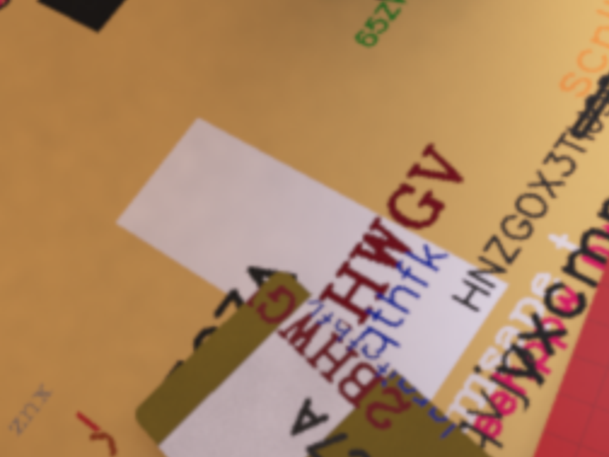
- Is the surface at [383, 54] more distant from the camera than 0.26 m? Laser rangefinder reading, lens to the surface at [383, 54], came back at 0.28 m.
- yes
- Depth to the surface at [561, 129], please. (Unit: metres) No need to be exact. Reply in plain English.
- Depth: 0.25 m.
